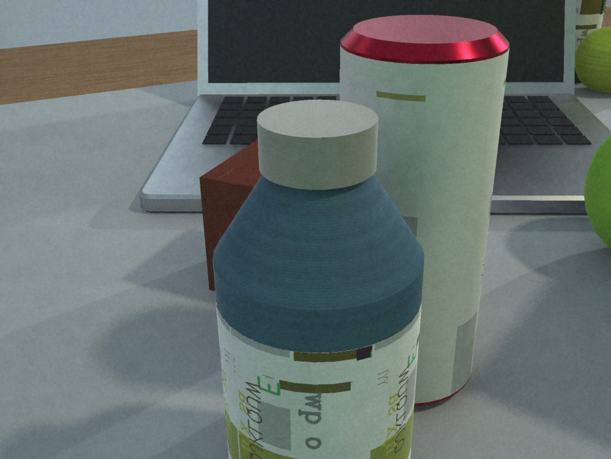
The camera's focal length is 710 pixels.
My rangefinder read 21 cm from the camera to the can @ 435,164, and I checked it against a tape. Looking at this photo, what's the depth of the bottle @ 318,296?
approx. 16.3 cm
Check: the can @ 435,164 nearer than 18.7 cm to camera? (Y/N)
N
